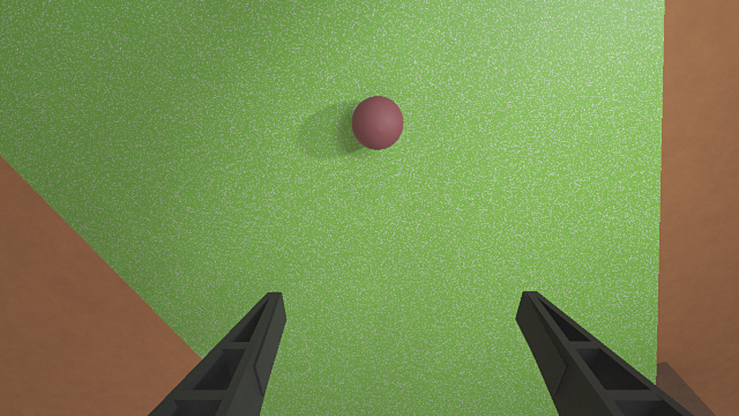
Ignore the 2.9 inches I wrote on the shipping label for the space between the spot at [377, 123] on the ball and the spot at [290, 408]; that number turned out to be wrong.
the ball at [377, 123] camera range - 13 inches
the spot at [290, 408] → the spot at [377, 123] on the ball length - 23.5 inches
